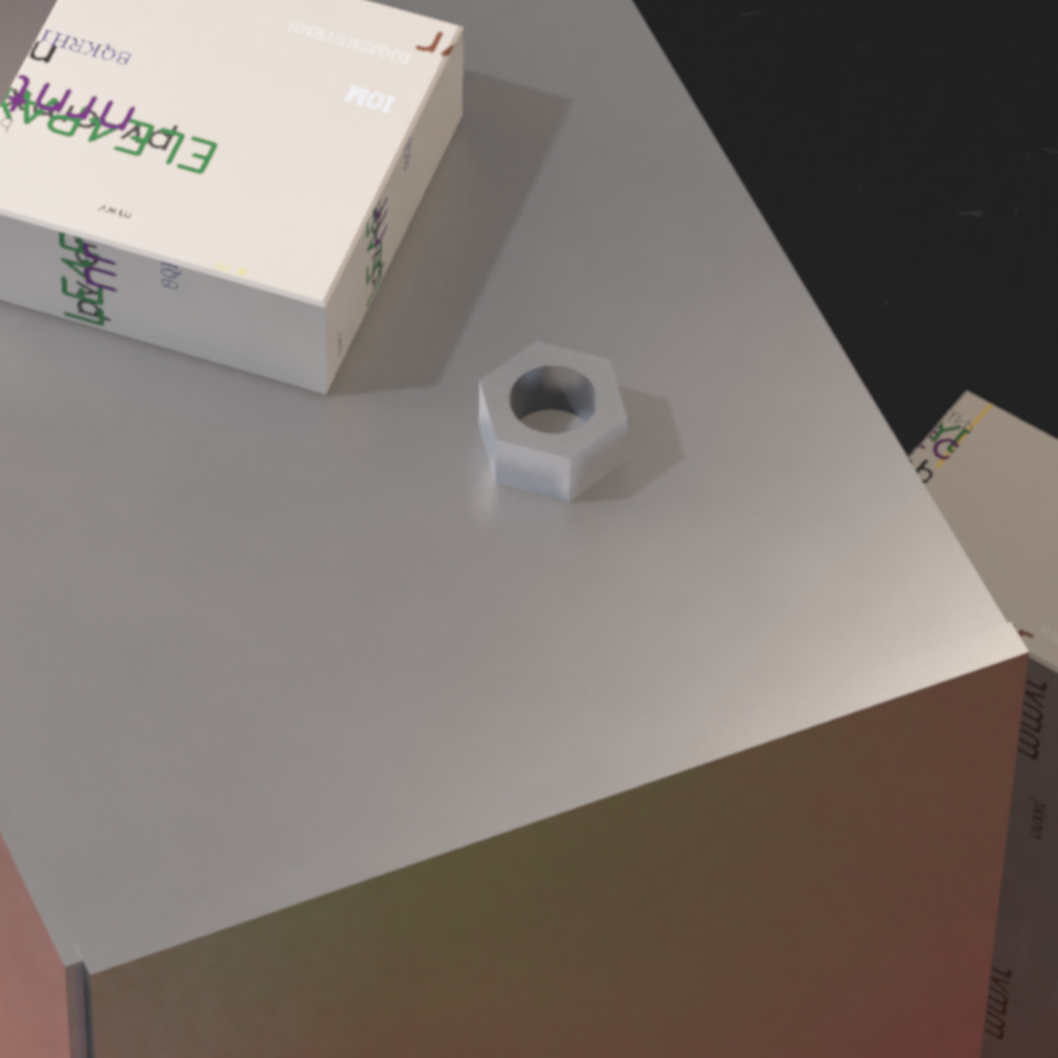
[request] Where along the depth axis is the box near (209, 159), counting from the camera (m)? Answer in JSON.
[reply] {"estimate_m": 1.39}
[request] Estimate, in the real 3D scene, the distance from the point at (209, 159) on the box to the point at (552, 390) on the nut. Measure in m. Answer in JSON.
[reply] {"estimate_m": 0.08}
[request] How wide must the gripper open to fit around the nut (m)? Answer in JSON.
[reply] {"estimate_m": 0.03}
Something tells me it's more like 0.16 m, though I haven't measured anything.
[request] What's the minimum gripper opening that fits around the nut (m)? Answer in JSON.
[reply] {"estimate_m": 0.03}
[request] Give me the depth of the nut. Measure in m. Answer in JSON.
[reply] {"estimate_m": 1.38}
